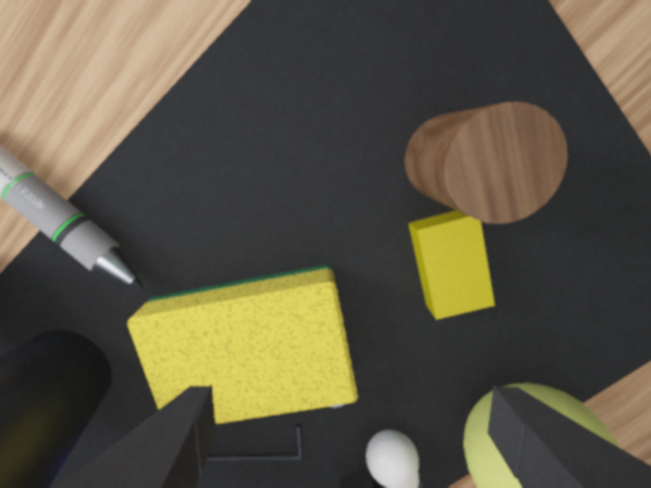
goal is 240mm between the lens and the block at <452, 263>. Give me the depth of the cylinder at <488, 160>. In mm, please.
around 129mm

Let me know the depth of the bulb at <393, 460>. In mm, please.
around 199mm

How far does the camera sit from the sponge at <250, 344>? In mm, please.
around 175mm

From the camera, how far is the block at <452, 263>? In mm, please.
around 180mm

